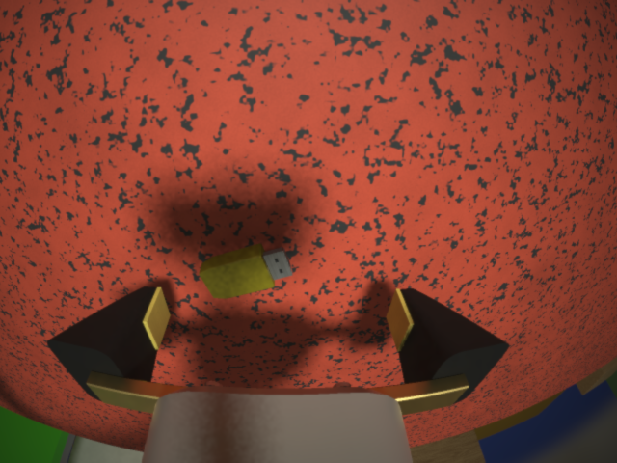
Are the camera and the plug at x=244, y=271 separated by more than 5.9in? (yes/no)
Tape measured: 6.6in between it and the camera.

Yes

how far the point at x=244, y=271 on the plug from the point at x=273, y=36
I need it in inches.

Roughly 4.9in

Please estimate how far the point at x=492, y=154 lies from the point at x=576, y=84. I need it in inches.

Roughly 3.8in

